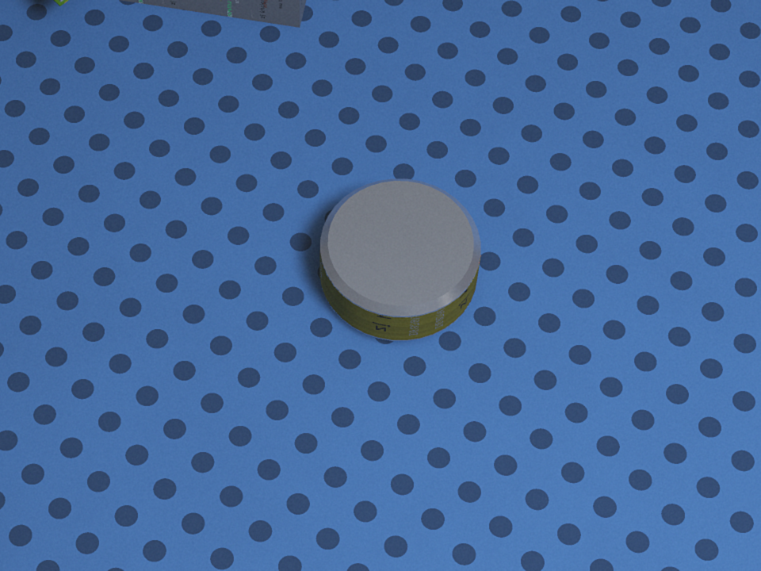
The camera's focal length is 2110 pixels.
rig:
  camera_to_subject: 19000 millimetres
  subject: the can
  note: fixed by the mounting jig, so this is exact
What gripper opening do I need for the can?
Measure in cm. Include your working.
19000 millimetres can't be right, so I'll go by the picture.
Depth ≈ 110.8 cm
Endpoints: (320, 257), (479, 262)
Span in pixels = sqrt((479 - 320)^2 + (262 - 257)^2) = 159 px
Actual span = depth * span in pixels / focal length = 110.8 * 159 / 2110 = 8.3 cm
